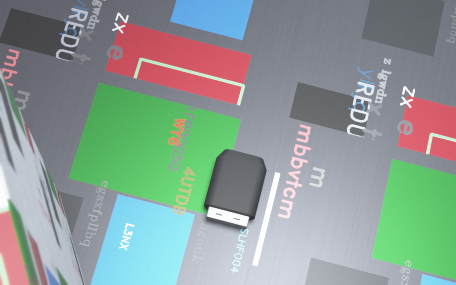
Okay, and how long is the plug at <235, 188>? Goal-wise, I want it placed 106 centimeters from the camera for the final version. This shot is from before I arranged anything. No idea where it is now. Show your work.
Depth: about 55.6 cm
Endpoints: (226, 223), (244, 152)
Size in the image = sqrt((244 - 226)^2 + (223 - 152)^2) = 73 px
Focal length: about 930 px
Real size = depth * size in the image / focal length = 55.6 * 73 / 930 = 4.4 cm
